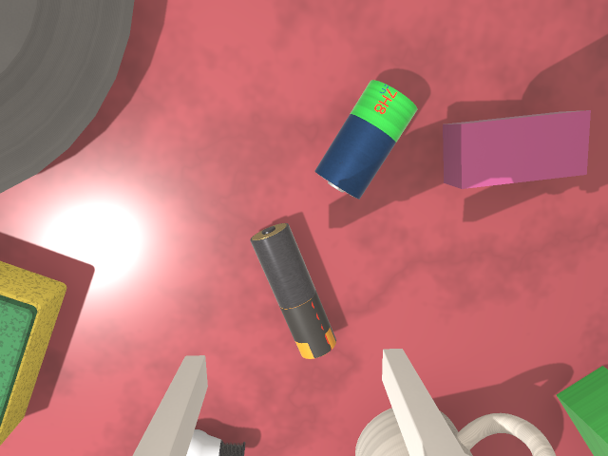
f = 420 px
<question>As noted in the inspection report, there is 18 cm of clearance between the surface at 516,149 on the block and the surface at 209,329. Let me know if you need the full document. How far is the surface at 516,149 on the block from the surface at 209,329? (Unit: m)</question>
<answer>0.18 m.</answer>
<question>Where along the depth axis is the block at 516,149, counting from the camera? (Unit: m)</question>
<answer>0.197 m.</answer>
